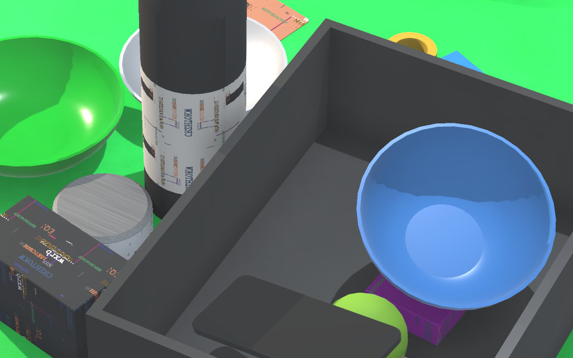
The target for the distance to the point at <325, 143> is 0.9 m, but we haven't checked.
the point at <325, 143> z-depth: 2 m
